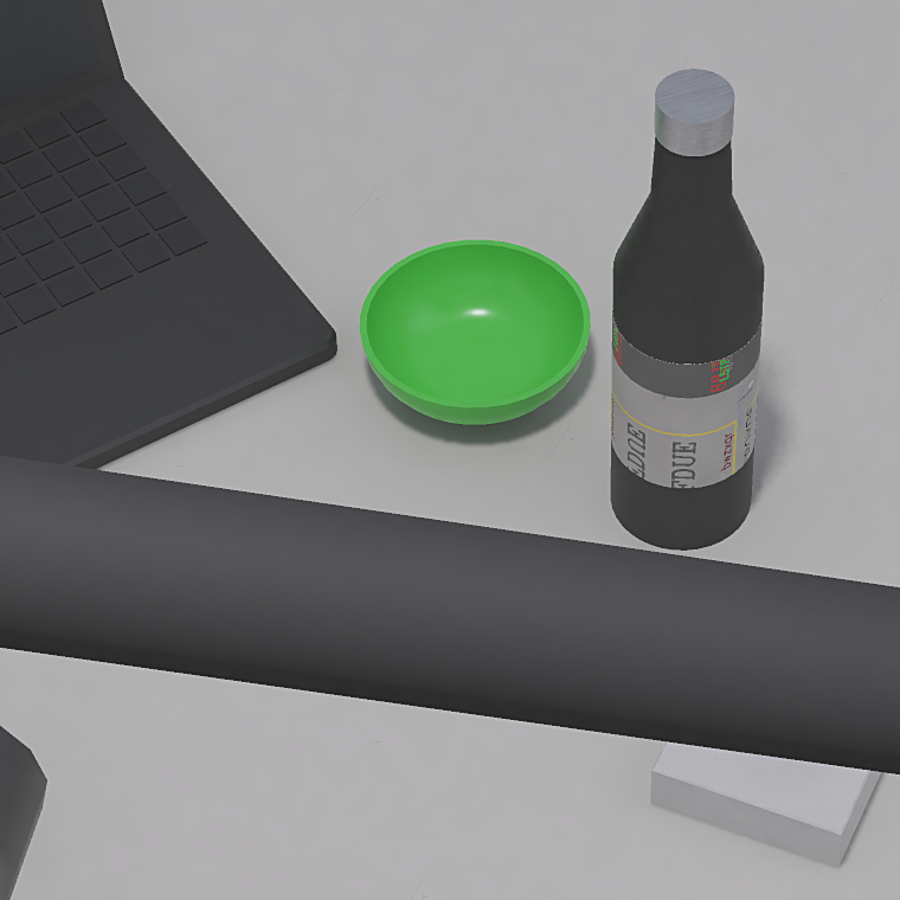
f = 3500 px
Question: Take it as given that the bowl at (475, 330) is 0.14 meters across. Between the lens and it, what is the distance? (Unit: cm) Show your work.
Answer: Actual span ≈ 14.0 cm (as stated)
Endpoints: (360, 332), (589, 332)
Apparent span = 589 - 360 = 229 px
Distance from the camera = focal length · actual span / apparent span = 3500 · 14.0 / 229 = 214.0 cm
